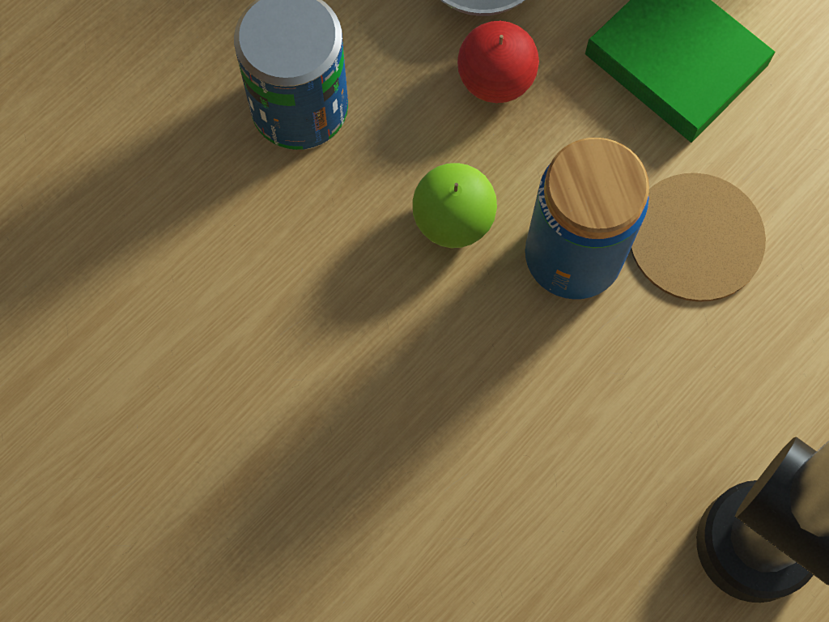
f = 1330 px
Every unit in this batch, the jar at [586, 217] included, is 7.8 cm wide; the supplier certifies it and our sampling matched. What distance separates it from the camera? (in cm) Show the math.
True span ≈ 7.8 cm (given)
Edges: (536, 196), (634, 239)
Span in pixels = √((634 - 536)² + (239 - 196)²) = 107 px
Distance = focal length · true span / span in pixels = 1330 · 7.8 / 107 = 97.0 cm
